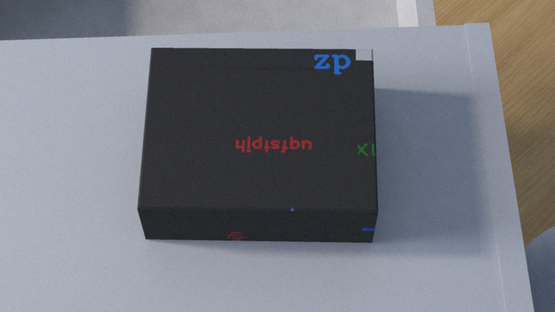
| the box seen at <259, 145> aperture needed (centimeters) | 9 |
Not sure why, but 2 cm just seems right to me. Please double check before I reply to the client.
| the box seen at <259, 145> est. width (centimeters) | 9 |
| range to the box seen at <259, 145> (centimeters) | 39 |
